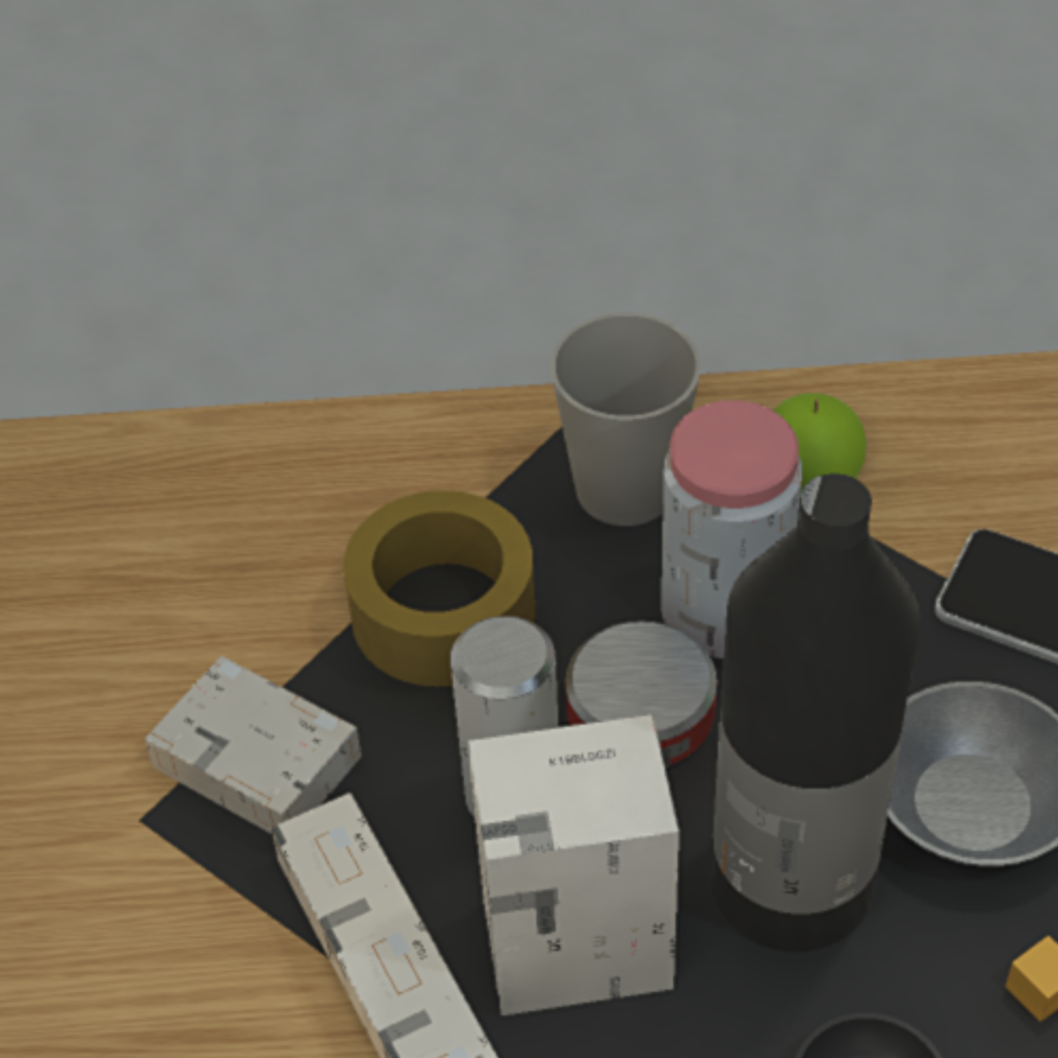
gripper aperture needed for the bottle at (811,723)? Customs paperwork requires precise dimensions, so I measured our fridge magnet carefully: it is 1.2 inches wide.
3.4 inches
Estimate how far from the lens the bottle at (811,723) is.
37.6 inches
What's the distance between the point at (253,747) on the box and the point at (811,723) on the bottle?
14.1 inches
